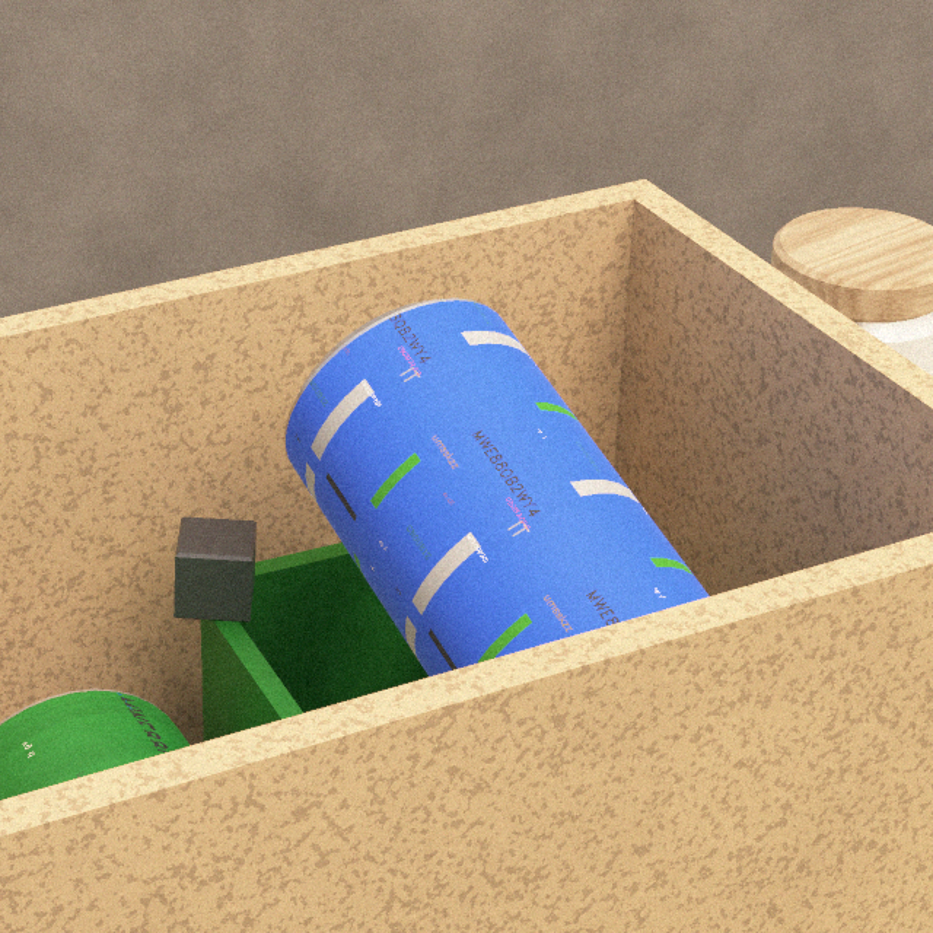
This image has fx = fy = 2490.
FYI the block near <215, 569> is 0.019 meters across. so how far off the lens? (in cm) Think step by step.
Actual size = 1.9 cm (your figure)
Opposite edges: (176, 567), (254, 571)
Size in pixels = √((254 − 176)² + (571 − 567)²) = 78 px
Distance = focal length × actual size / size in pixels = 2490 × 1.9 / 78 = 60.7 cm
